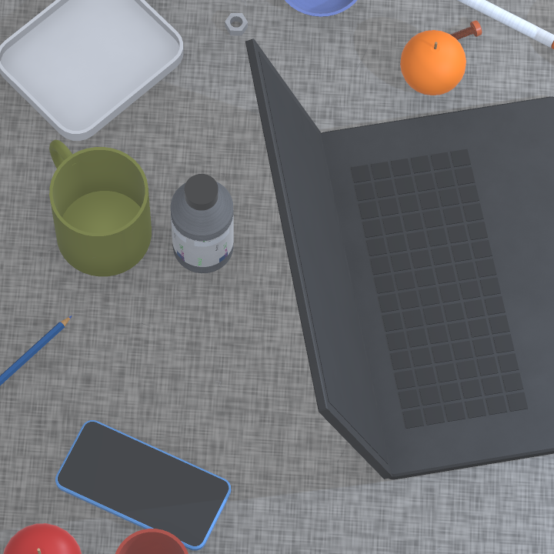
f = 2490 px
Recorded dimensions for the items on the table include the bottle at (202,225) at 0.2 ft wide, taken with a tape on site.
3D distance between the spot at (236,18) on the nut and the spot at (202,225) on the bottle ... 1 ft
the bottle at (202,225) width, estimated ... 0.2 ft
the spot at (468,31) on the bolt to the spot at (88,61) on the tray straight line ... 1.3 ft
